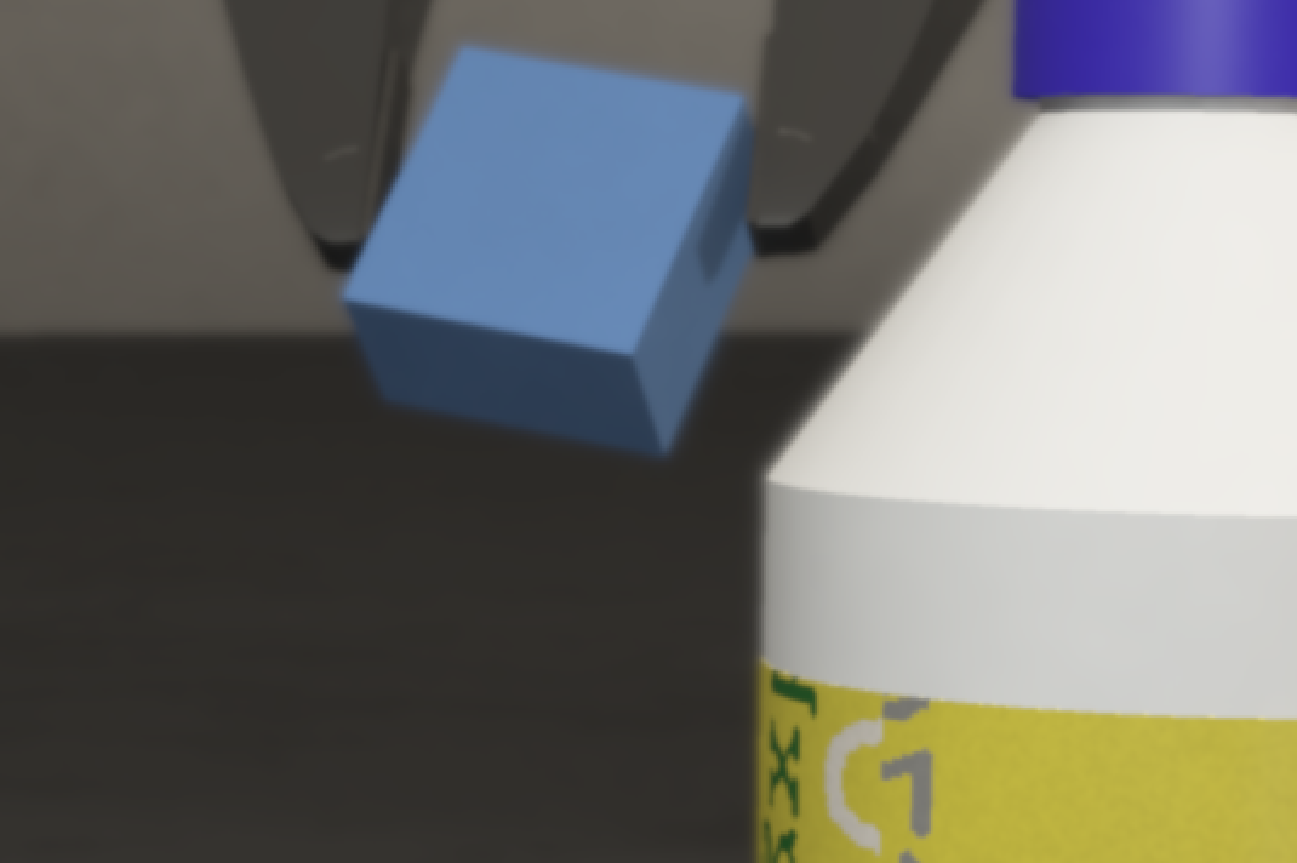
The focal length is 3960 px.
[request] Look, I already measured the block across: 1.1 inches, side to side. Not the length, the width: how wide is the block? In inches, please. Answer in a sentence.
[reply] The span of the block from edge to edge is 1.1 inches.
